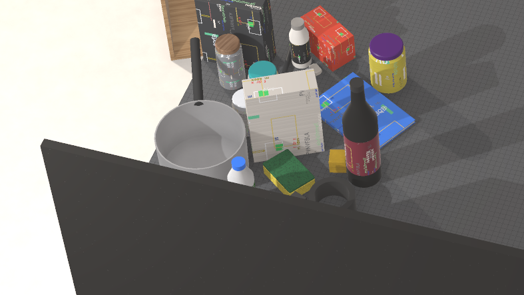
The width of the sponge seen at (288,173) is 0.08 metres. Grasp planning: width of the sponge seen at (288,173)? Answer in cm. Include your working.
Real size = 8.0 cm (from the question)
Answer: 8.0 cm
